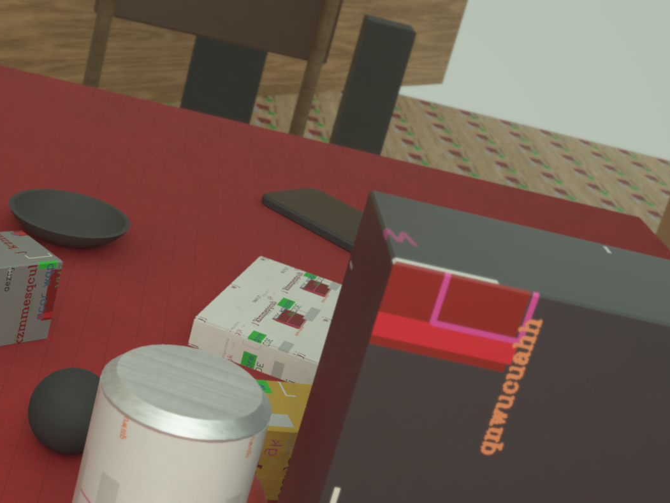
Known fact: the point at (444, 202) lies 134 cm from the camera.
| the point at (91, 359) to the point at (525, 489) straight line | 42 cm |
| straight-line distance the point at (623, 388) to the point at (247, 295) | 50.4 cm |
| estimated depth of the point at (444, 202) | 134 cm |
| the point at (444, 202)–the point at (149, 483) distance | 94.8 cm |
